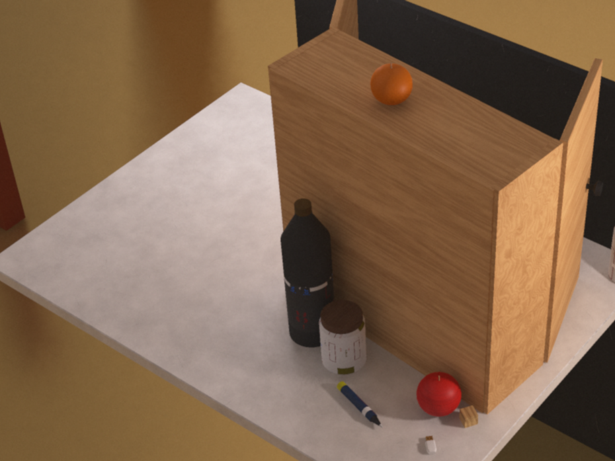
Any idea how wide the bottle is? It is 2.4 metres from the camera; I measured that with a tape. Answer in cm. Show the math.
Depth ≈ 240.0 cm (as stated)
Edge pixels: (284, 274), (332, 271)
Size in pixels = √((332 - 284)² + (274 - 271)²) = 48 px
Focal length ≈ 1340 px
Real size = depth × size in pixels / focal length = 240.0 × 48 / 1340 = 8.6 cm
